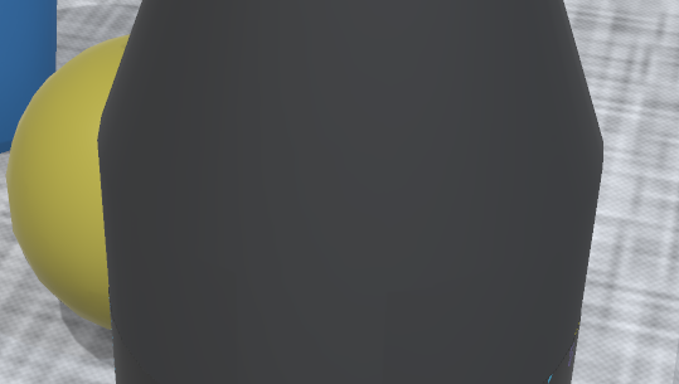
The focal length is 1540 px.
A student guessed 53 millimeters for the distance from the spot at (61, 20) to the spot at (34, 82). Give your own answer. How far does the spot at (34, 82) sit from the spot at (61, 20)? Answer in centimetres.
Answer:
Approximately 6.9 centimetres.
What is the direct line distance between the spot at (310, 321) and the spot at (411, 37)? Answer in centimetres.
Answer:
Approximately 3.2 centimetres.
